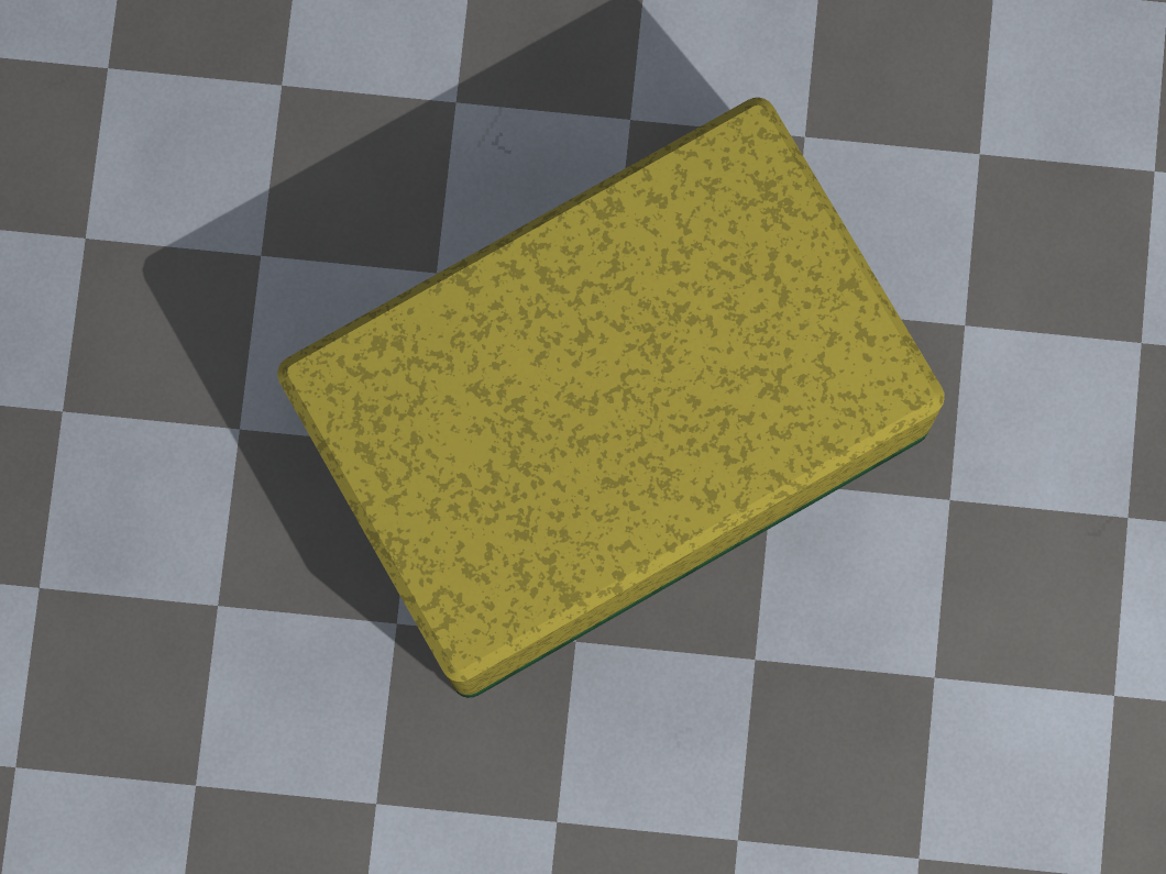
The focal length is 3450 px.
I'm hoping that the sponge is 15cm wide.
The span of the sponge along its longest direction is 10.3cm.
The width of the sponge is 7.1cm.
